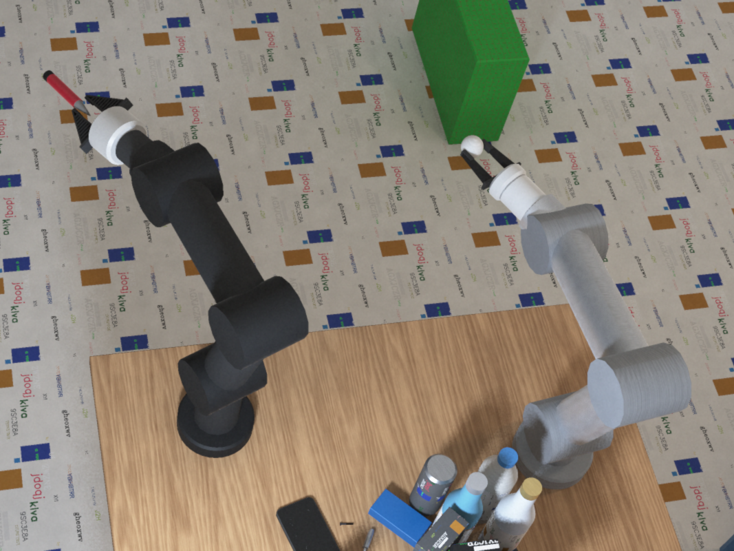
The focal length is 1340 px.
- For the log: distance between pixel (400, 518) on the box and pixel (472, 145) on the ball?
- ~2.2 ft.
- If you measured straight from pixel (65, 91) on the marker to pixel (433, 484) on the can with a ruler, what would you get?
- ~2.8 ft.
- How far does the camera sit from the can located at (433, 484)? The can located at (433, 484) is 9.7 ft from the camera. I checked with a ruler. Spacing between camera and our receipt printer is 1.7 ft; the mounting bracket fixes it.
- 9.7 ft.
